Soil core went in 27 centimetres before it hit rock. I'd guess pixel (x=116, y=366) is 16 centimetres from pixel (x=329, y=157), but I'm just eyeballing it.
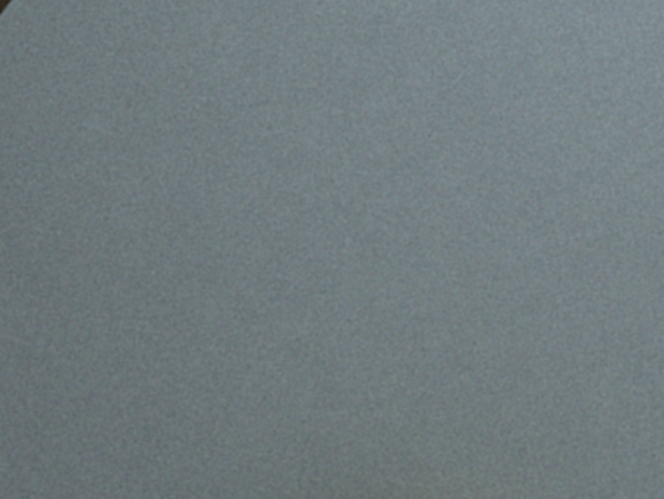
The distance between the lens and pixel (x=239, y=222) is 33 centimetres.
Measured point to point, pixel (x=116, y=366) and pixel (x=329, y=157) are 13 centimetres apart.
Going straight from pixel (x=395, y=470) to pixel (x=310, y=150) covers 15 centimetres.
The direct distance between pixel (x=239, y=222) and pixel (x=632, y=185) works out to 17 centimetres.
